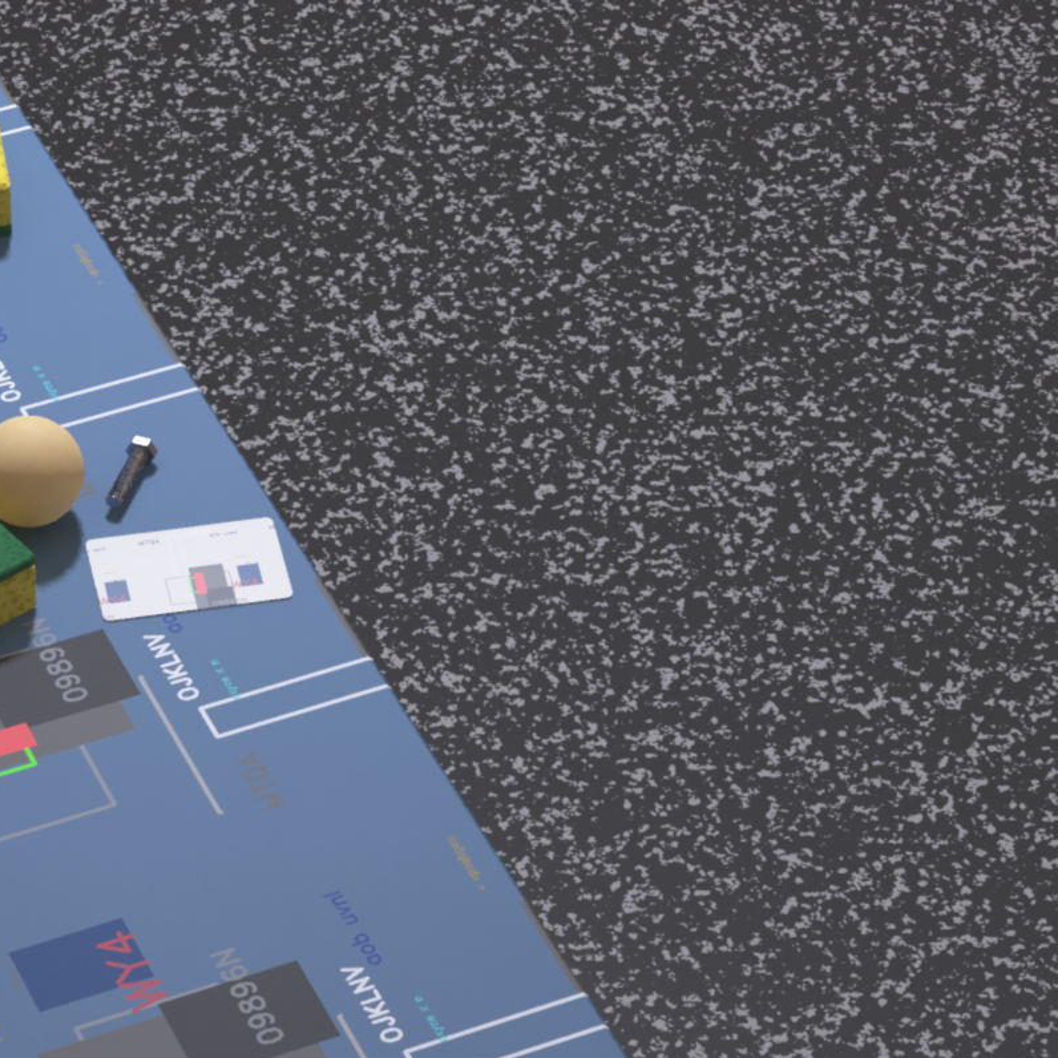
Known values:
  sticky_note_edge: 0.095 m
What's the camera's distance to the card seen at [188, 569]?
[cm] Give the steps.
Physical span ≈ 8.5 cm
Endpoints: (94, 581), (282, 557)
Apparent span = √((282 - 94)² + (581 - 557)²) = 190 px
Focal length ≈ 4980 px
Depth = focal length × physical span / apparent span = 4980 × 8.5 / 190 = 222.8 cm
